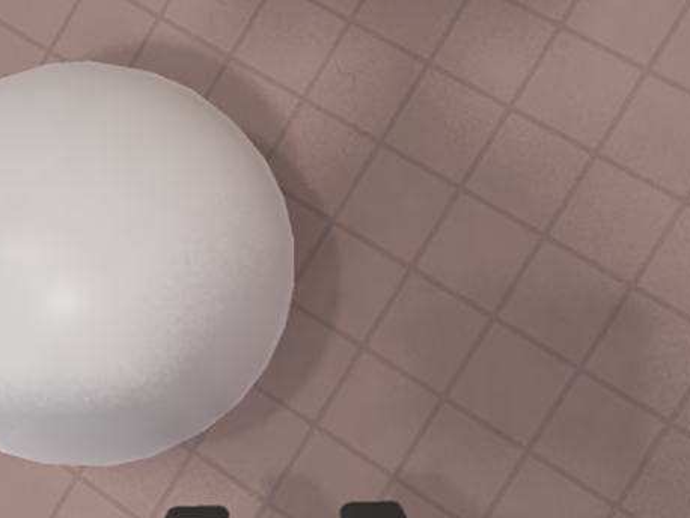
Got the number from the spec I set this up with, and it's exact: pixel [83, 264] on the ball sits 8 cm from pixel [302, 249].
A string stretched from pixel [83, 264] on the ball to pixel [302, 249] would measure 8 cm.
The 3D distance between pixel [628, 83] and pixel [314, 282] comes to 8.8 cm.
